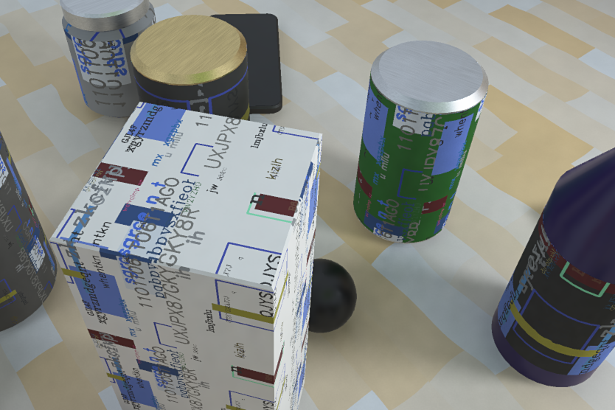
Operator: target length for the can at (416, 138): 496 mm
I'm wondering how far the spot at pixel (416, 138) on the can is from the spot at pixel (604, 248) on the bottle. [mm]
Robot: 112 mm
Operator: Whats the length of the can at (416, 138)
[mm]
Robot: 131 mm
